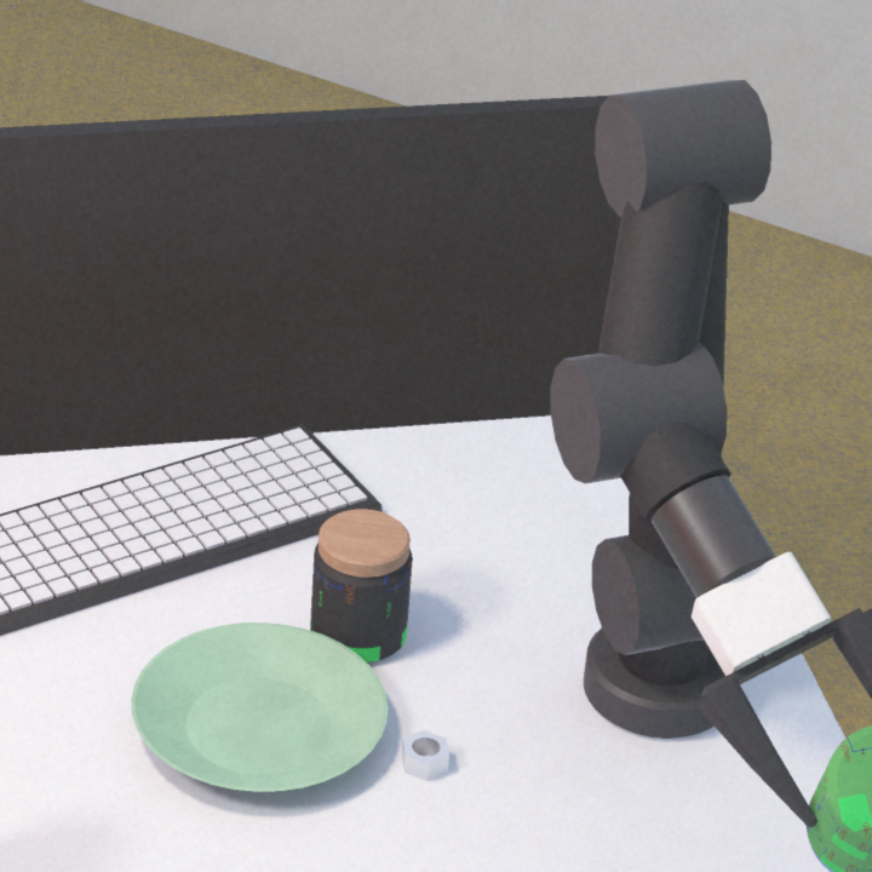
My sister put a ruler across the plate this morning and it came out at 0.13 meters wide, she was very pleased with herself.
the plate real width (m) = 0.13
